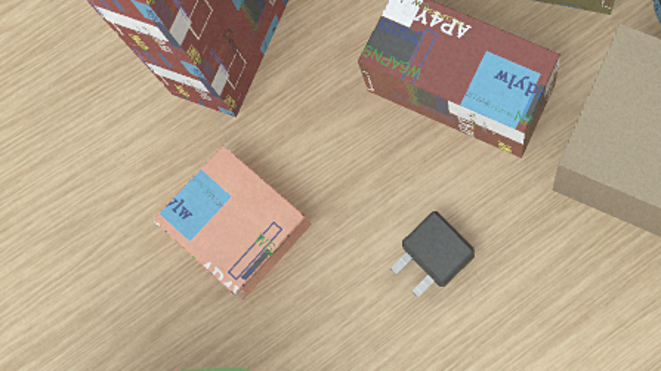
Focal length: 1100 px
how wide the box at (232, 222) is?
~0.085 metres
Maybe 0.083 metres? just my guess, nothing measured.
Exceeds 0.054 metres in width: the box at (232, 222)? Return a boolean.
true
